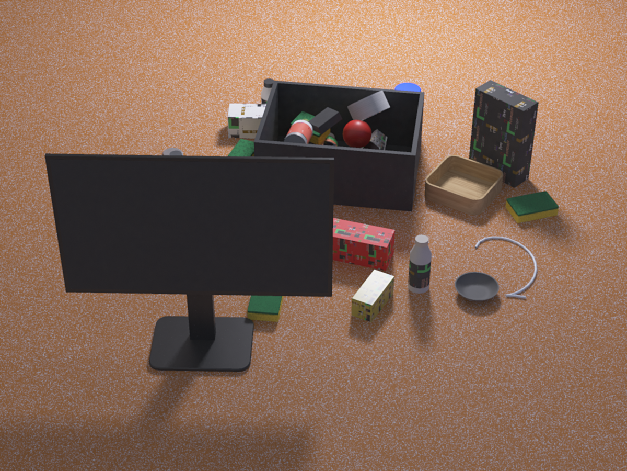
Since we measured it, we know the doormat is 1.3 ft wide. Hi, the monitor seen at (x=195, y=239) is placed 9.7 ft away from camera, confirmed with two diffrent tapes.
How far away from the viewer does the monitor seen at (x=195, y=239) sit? 9.7 ft
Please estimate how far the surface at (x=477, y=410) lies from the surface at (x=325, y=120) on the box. 3.6 ft
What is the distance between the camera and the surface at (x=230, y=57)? 14.2 ft
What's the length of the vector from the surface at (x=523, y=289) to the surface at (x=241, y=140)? 3.4 ft
